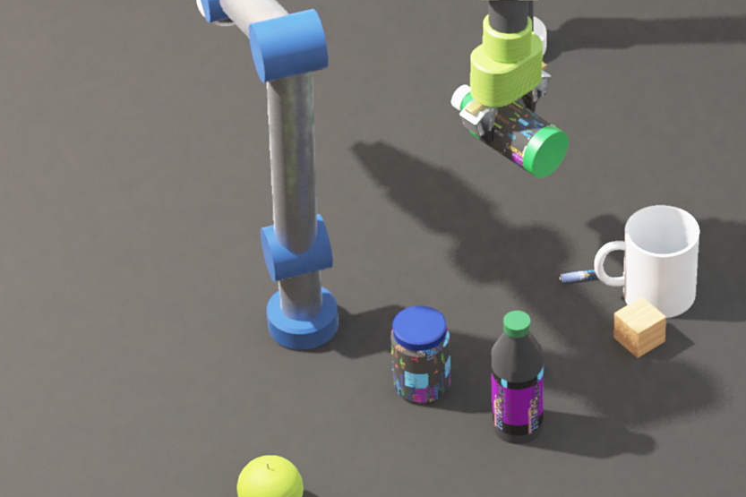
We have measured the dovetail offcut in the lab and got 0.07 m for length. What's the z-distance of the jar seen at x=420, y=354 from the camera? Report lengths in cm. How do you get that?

True size ≈ 11.5 cm
Edges: (419, 306), (422, 401)
Size in pixels = √((422 - 419)² + (401 - 306)²) = 95 px
Focal length ≈ 2650 px
Distance from the camera = focal length × true size / size in pixels = 2650 × 11.5 / 95 = 320.8 cm
